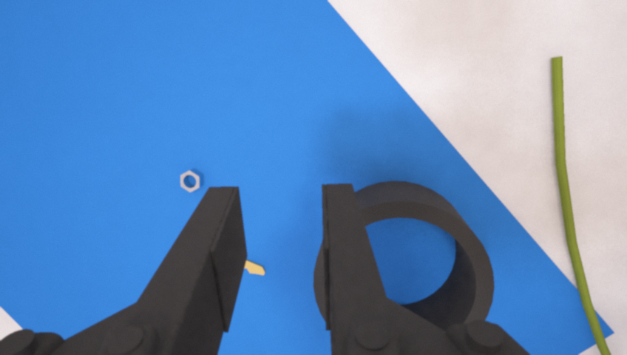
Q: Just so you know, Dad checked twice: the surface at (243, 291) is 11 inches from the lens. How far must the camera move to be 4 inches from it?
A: 7 inches
